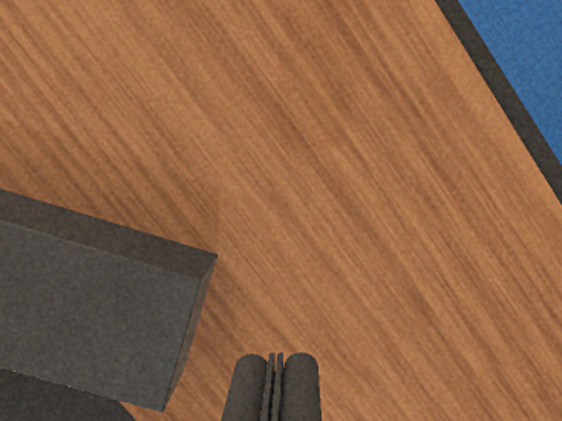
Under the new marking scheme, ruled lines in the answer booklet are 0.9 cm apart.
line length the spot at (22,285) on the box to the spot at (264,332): 11 cm.
